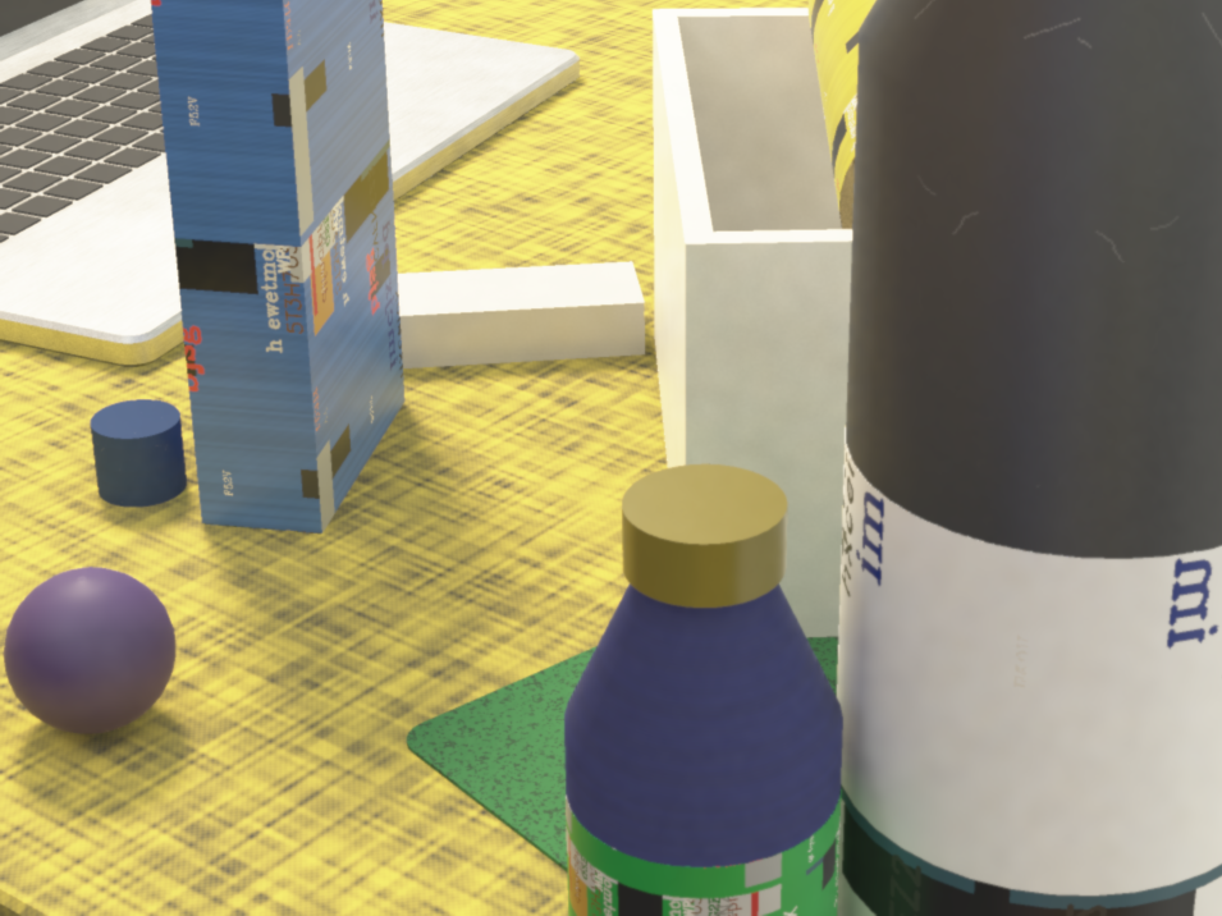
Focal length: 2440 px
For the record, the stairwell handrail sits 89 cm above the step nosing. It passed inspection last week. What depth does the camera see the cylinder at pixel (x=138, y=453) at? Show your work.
True size ~ 2.6 cm
Opposite edges: (95, 458), (183, 448)
Size in the image = sqrt((183 - 95)**2 + (458 - 448)**2) = 89 px
Distance from the camera = focal length * true size / size in the image = 2440 * 2.6 / 89 = 71.3 cm
